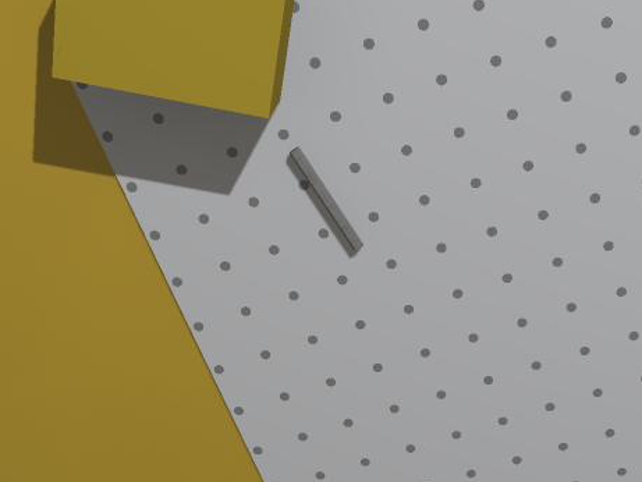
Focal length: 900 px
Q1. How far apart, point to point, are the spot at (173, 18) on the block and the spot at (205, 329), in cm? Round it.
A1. 13 cm

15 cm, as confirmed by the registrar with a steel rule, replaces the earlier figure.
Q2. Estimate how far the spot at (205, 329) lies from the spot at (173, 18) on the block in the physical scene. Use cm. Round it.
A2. 15 cm

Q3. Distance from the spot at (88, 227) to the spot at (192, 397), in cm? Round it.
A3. 10 cm

